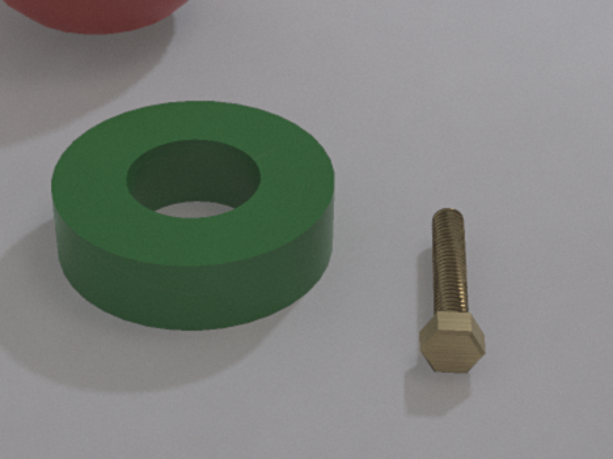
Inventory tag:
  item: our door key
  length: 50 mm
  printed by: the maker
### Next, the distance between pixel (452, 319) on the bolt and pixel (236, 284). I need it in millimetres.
49

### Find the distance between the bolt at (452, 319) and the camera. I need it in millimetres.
330

